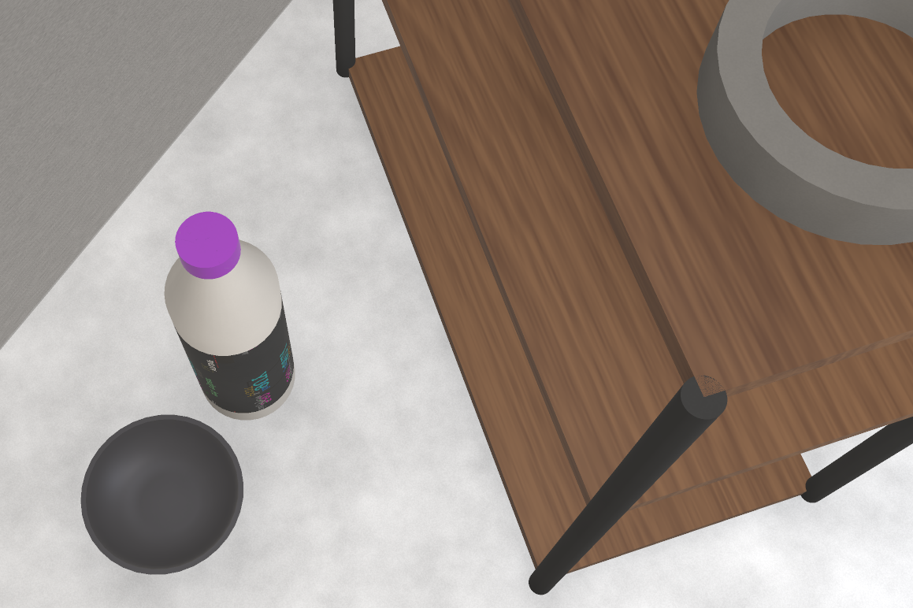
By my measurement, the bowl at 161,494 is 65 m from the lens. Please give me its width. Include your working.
65 m can't be right, so I'll go by the picture.
Distance ≈ 65.3 cm
Edge pixels: (103, 553), (221, 435)
Size in pixels = √((221 − 103)² + (553 − 435)²) = 167 px
Focal length ≈ 1110 px
Physical size = distance × size in pixels ÷ focal length = 65.3 × 167 ÷ 1110 = 9.8 cm
